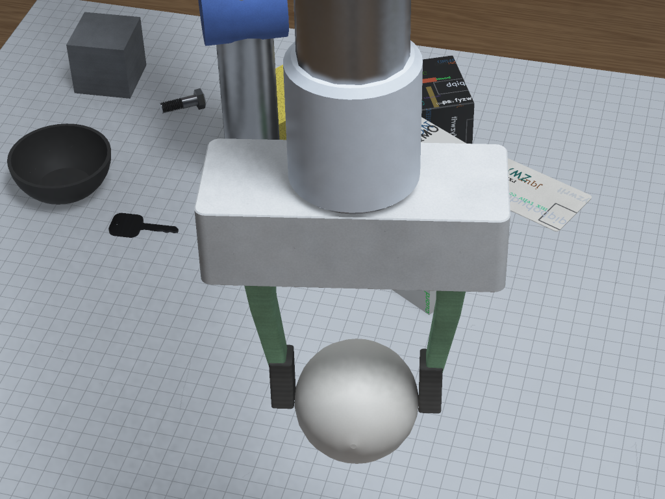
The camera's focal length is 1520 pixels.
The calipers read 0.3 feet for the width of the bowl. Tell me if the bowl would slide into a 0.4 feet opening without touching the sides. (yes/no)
Yes

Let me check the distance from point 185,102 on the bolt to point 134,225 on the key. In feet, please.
Around 0.6 feet

